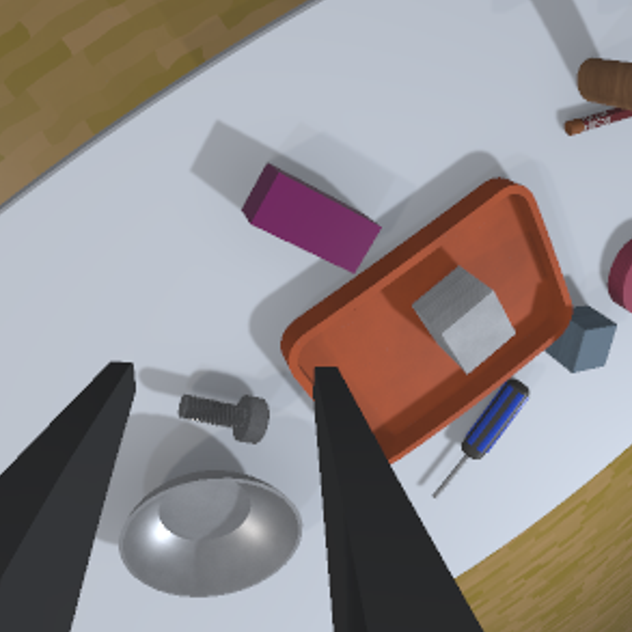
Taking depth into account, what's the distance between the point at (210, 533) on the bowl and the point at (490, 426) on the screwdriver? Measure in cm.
Approximately 23.1 centimeters
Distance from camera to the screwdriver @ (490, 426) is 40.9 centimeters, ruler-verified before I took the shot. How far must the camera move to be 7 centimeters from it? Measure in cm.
33.9 centimeters
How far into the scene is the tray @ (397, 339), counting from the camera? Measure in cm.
Approximately 36.3 centimeters
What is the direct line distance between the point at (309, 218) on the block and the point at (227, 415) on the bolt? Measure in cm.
Approximately 12.6 centimeters
